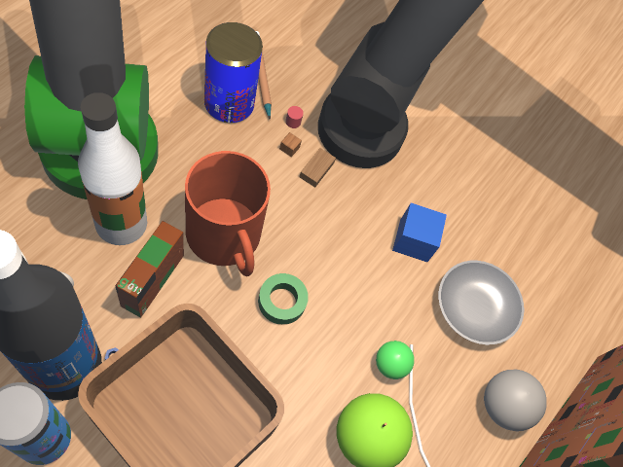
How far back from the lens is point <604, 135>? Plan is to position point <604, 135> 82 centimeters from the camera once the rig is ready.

98.8 centimeters

